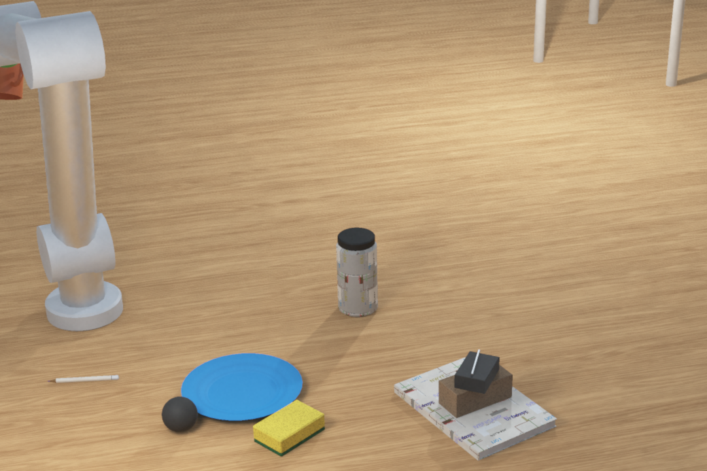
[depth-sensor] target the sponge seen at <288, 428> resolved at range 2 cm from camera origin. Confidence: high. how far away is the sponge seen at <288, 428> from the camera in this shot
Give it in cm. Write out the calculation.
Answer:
2 cm can't be right, so I'll go by the picture.
Actual size ≈ 10.6 cm
Endpoints: (260, 445), (317, 411)
Apparent size = √((317 - 260)² + (445 - 411)²) = 66 px
Focal length ≈ 1300 px
Distance from the camera = focal length · actual size / apparent size = 1300 · 10.6 / 66 = 208.8 cm
